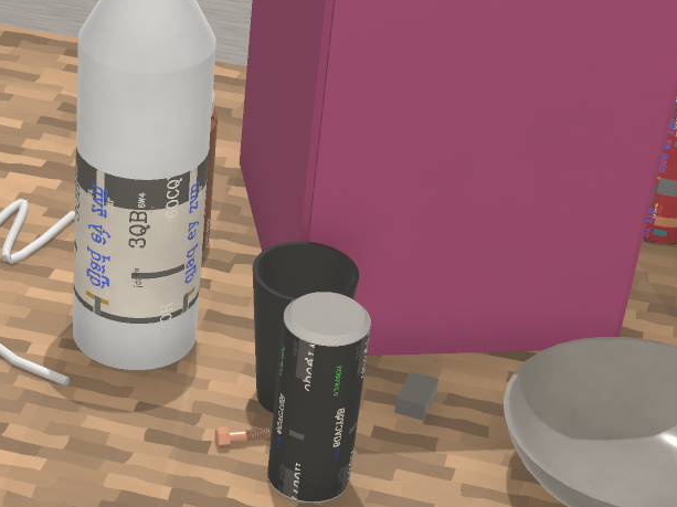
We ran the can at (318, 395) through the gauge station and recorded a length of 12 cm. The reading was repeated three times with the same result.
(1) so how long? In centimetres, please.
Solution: 12
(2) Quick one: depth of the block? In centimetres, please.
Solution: 113.7
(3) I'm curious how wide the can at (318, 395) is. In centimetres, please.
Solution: 4.5
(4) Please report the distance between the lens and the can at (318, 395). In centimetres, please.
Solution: 102.6
